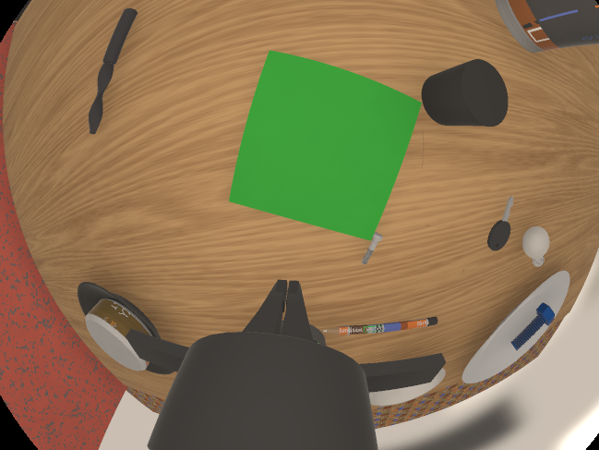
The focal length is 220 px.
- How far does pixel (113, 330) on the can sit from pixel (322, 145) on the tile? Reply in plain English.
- I get 233 mm.
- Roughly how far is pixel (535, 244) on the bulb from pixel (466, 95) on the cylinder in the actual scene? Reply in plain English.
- My estimate is 153 mm.
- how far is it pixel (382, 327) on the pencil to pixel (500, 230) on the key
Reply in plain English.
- About 127 mm, straight-line.
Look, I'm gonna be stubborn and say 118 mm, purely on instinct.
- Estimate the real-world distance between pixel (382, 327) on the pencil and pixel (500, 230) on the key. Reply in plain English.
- Close to 127 mm.
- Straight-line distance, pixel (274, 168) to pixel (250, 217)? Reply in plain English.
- The distance is about 34 mm.
